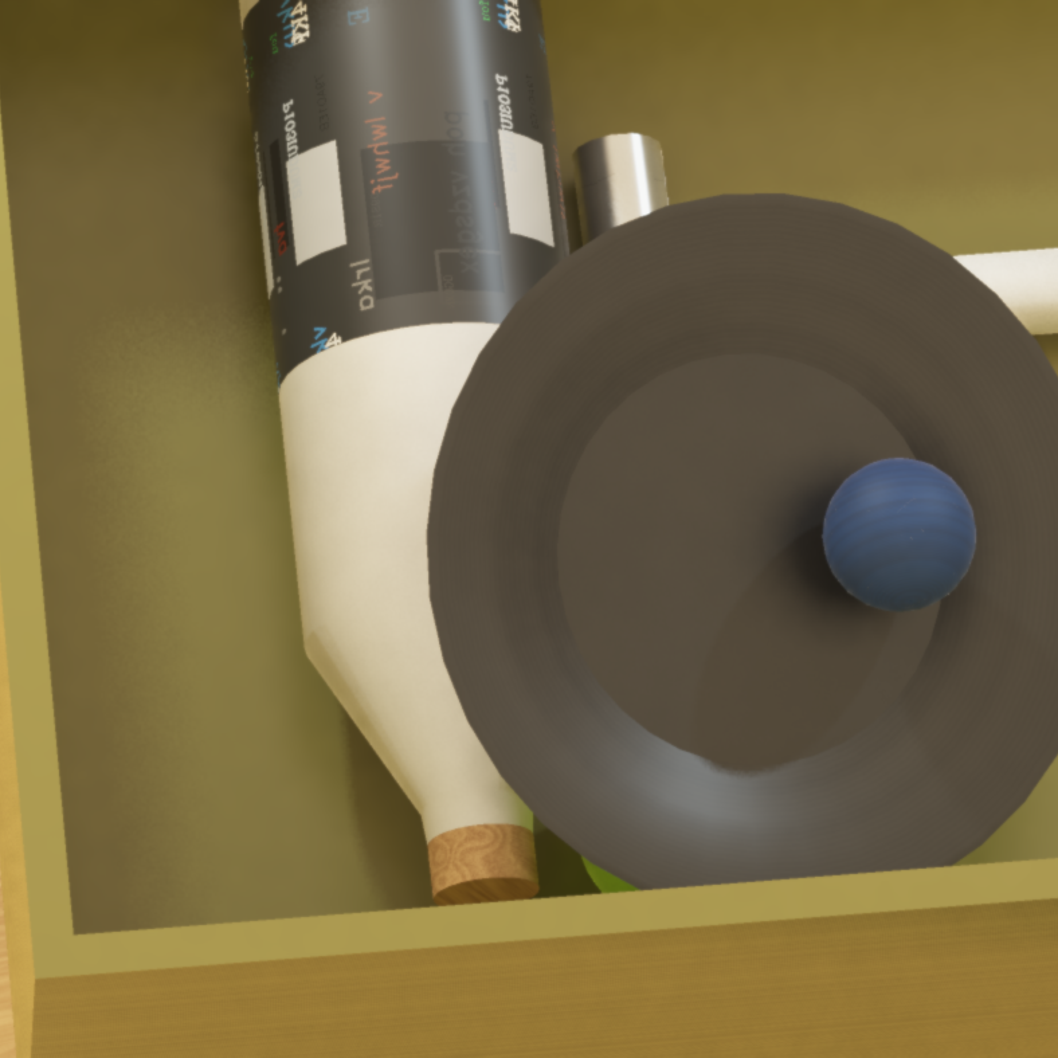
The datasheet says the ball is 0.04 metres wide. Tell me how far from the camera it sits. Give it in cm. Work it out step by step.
Actual size ≈ 4.0 cm (given)
Endpoints: (823, 535), (975, 535)
Size in the image = 975 − 823 = 152 px
Focal length ≈ 7900 px
Distance = focal length × actual size / size in the image = 7900 × 4.0 / 152 = 207.9 cm
